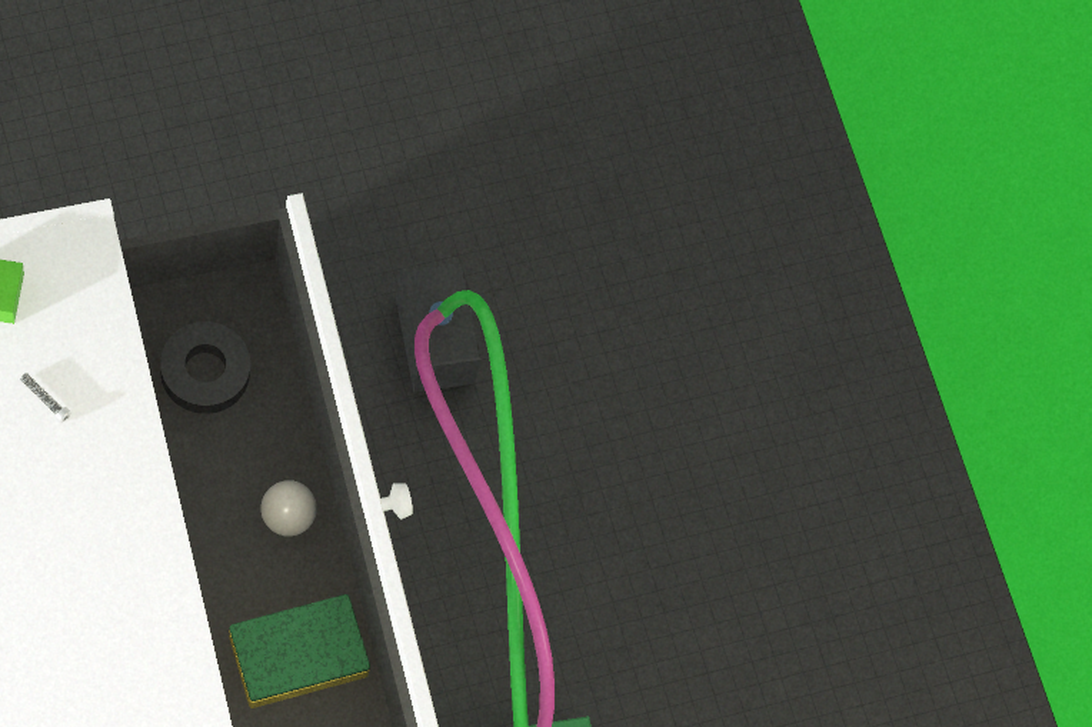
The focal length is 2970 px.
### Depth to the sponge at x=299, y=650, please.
223 cm.

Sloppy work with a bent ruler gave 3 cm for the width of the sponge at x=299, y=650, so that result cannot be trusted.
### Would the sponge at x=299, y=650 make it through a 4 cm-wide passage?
No.

